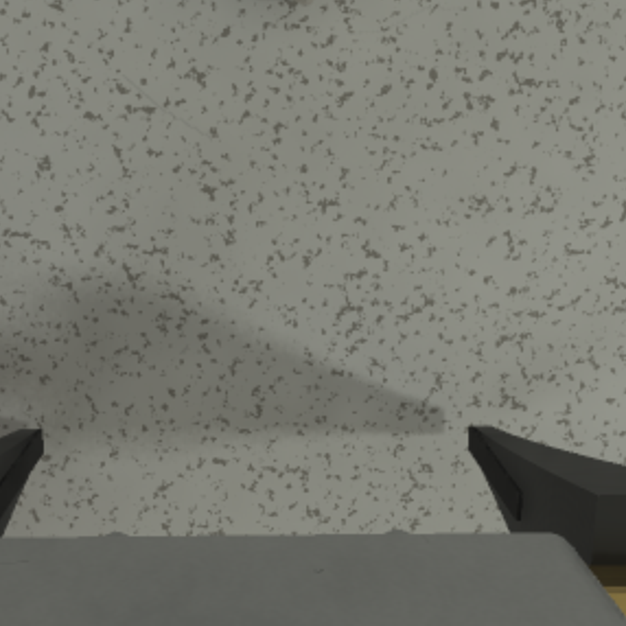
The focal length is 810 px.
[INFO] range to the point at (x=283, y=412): 16.5 cm
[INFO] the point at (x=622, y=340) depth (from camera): 17 cm
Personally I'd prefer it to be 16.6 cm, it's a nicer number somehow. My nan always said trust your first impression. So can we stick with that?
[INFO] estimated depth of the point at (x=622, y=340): 17 cm
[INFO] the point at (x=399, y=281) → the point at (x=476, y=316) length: 1.8 cm
